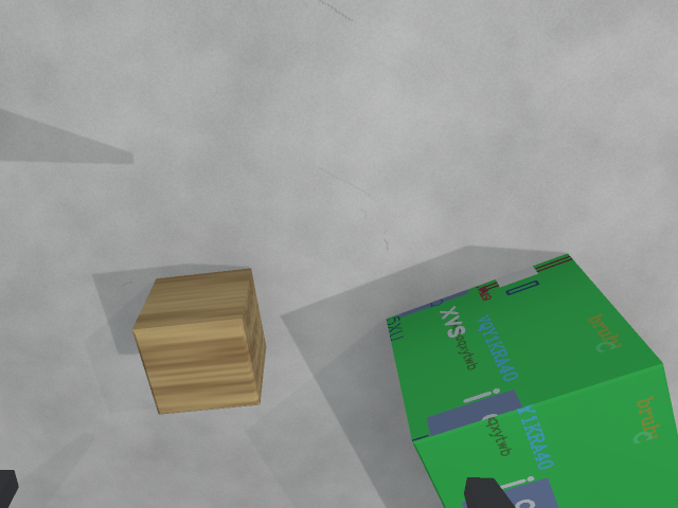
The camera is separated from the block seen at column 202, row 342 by 22.4 centimetres.
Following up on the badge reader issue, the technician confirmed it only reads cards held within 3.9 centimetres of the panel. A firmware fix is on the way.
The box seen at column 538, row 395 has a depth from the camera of 20.1 centimetres.
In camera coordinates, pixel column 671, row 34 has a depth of 22.3 centimetres.
